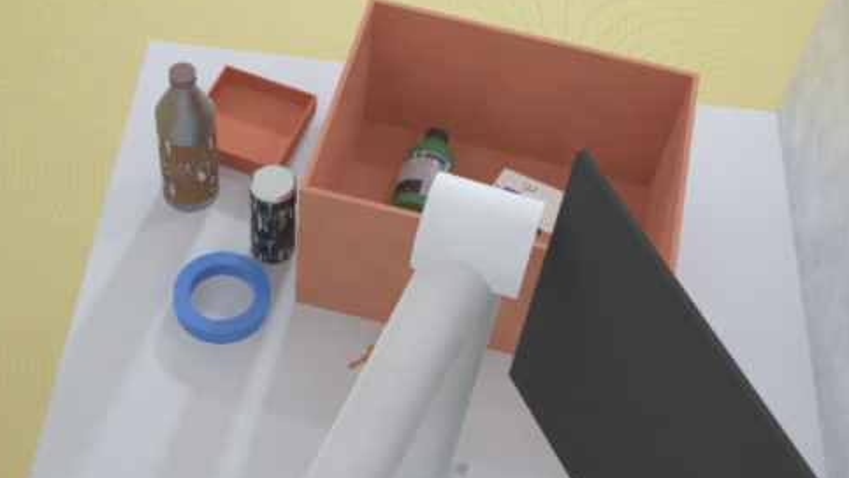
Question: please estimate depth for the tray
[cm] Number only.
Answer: 166

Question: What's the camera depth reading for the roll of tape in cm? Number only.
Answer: 144

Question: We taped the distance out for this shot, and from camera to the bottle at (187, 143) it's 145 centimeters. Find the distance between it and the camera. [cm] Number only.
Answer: 145

